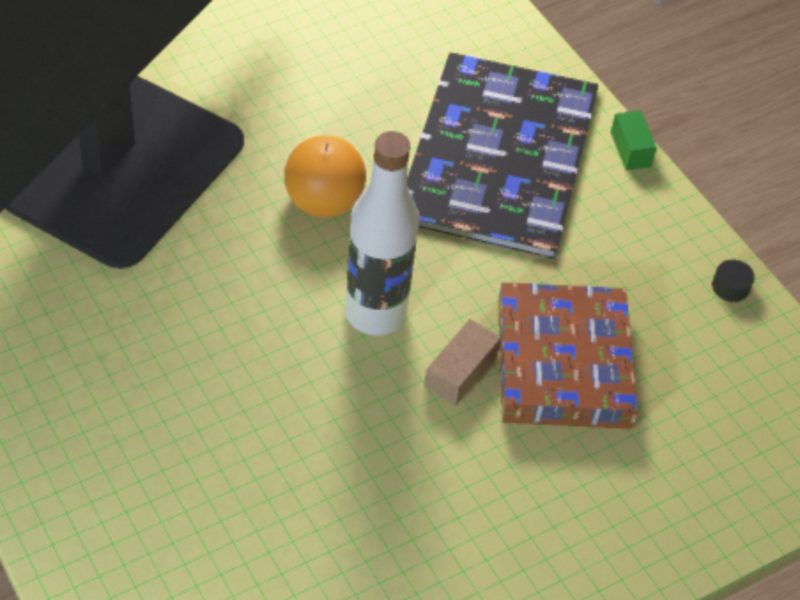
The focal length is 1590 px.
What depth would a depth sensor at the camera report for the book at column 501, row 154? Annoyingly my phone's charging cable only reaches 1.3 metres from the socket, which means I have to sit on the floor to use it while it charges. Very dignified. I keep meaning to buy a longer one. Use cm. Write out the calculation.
True size ≈ 16.1 cm
Endpoints: (422, 134), (576, 172)
Size in pixels = √((576 - 422)² + (172 - 134)²) = 159 px
Depth = focal length × true size / size in pixels = 1590 × 16.1 / 159 = 161.0 cm
